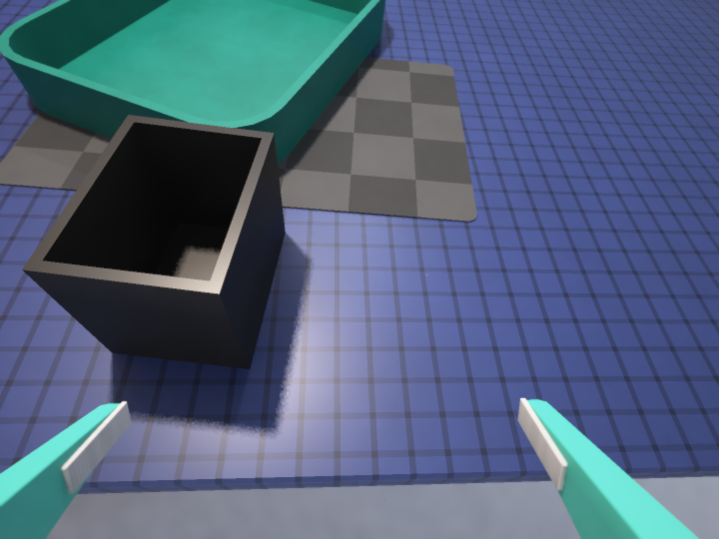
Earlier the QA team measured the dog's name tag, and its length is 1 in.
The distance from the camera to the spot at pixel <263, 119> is 10.9 in.
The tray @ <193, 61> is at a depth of 15 in.
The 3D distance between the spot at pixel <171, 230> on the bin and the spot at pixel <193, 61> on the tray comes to 8.1 in.
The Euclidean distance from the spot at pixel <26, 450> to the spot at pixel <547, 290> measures 11.9 in.
